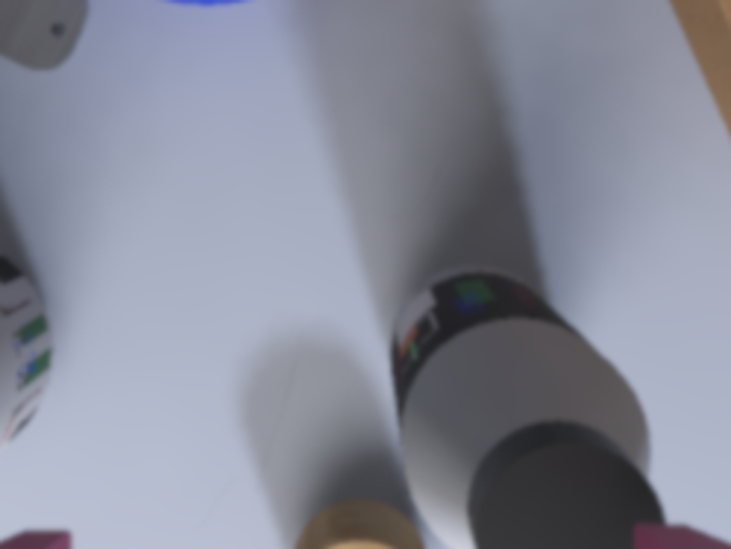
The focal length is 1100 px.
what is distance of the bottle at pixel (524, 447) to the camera The bottle at pixel (524, 447) has a depth from the camera of 7 inches.
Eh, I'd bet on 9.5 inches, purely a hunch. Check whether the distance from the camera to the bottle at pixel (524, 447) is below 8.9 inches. yes
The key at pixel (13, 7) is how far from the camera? Relative to the camera, the key at pixel (13, 7) sits at a depth of 11.9 inches.
